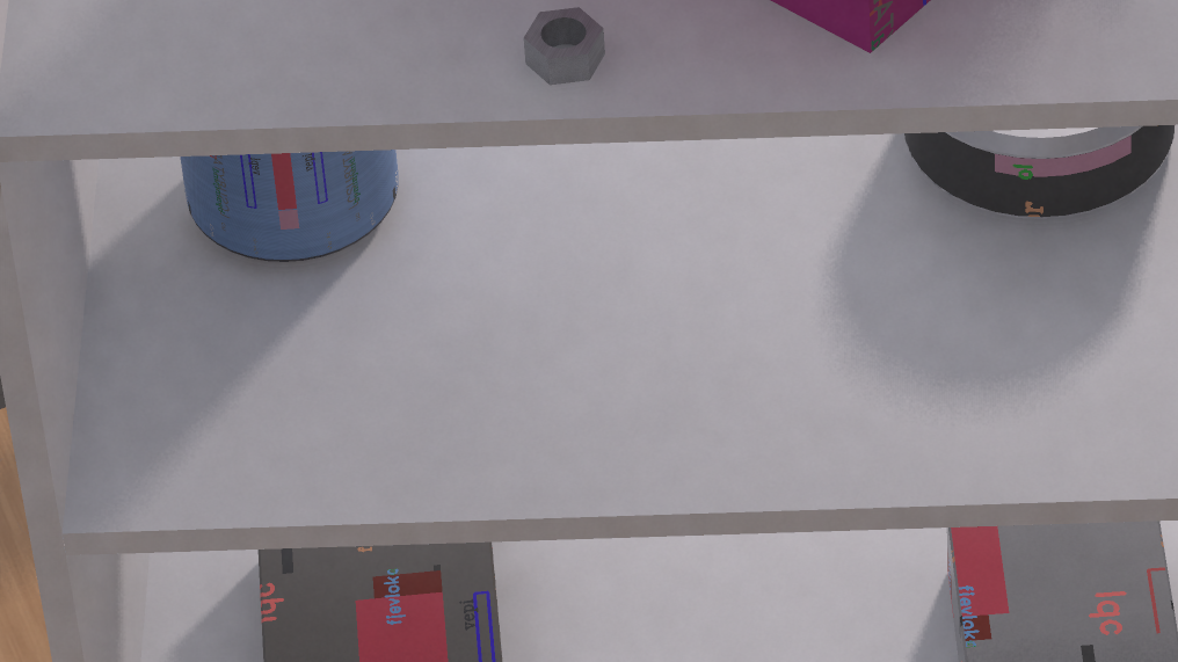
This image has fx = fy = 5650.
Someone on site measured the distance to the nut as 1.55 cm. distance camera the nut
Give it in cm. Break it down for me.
1.55 cm can't be right, so I'll go by the picture.
True size ≈ 2.2 cm
Opposite edges: (524, 50), (603, 41)
Size in pixels = √((603 - 524)² + (50 - 41)²) = 80 px
Distance = focal length × true size / size in pixels = 5650 × 2.2 / 80 = 155.4 cm
